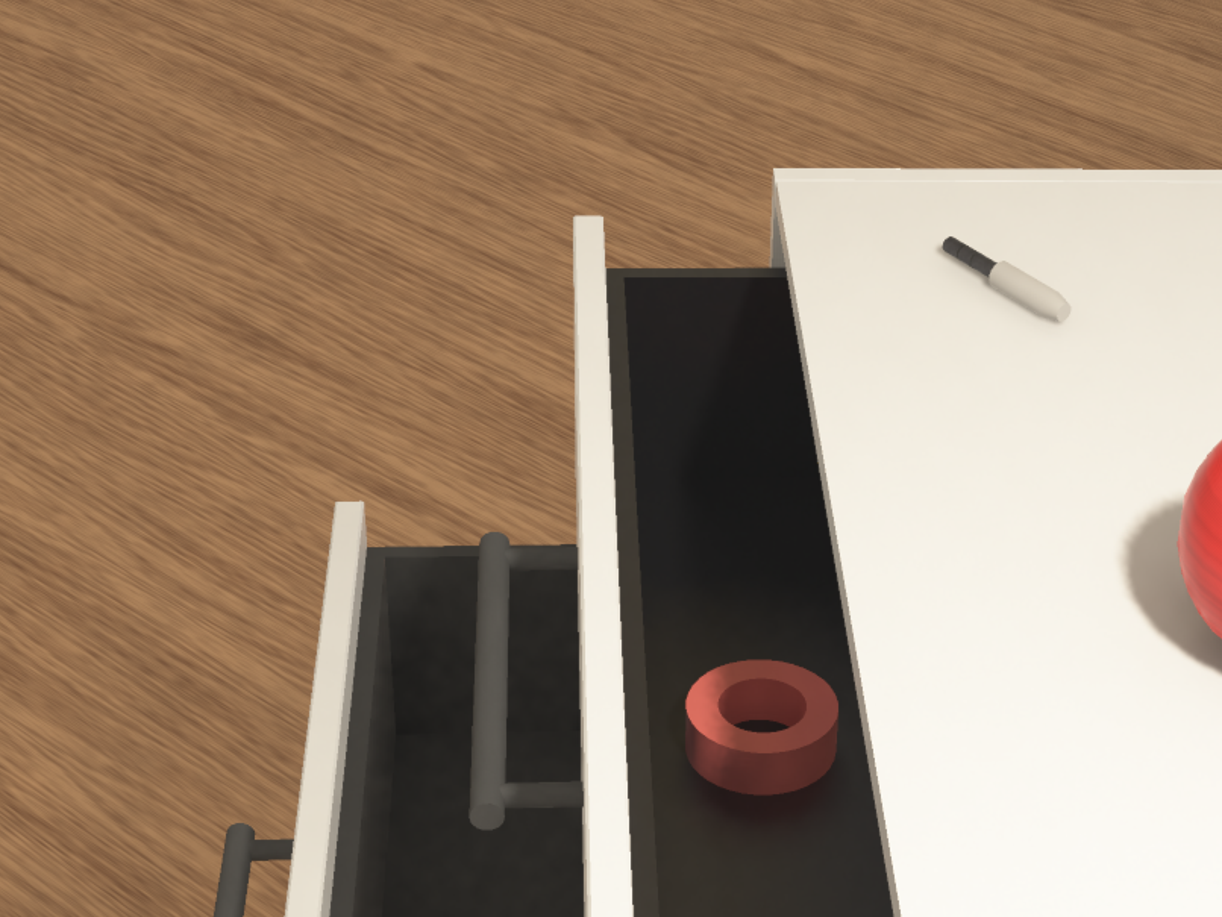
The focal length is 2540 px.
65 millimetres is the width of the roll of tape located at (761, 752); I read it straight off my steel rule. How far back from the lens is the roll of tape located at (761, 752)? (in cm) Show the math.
Real size ≈ 6.5 cm (as stated)
Edges: (686, 726), (836, 726)
Size in the image = 836 - 686 = 150 px
Distance from the camera = focal length · real size / size in the image = 2540 · 6.5 / 150 = 110.1 cm
